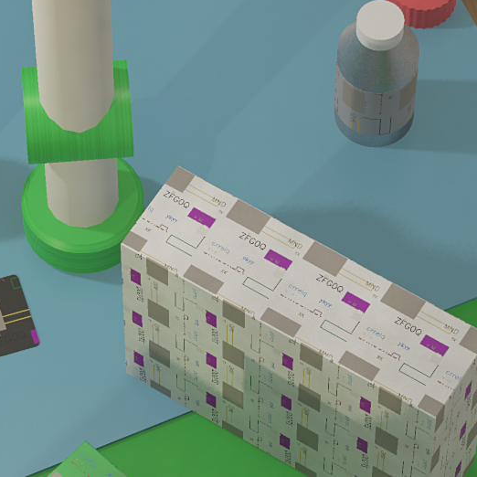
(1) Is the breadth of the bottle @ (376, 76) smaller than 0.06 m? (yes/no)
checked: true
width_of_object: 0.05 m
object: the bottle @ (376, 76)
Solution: yes
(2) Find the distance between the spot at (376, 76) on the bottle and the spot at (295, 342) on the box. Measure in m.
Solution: 0.25 m
